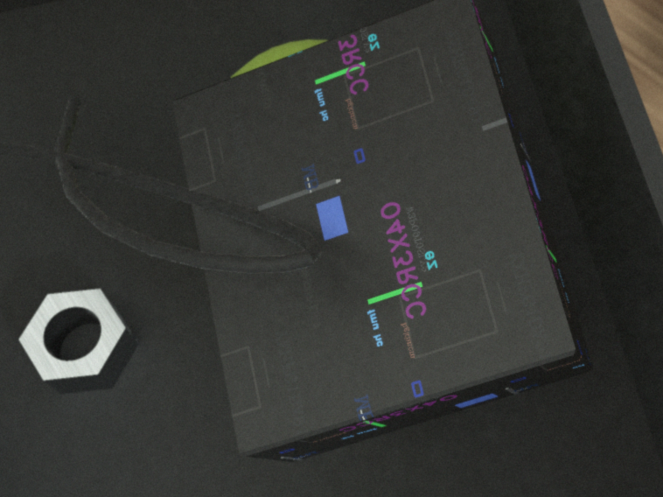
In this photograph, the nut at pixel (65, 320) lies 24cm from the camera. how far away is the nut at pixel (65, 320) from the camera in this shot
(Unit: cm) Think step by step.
Depth = 24.0 cm (from the question)
There's nothing to calculate: the depth is 24.0 cm.
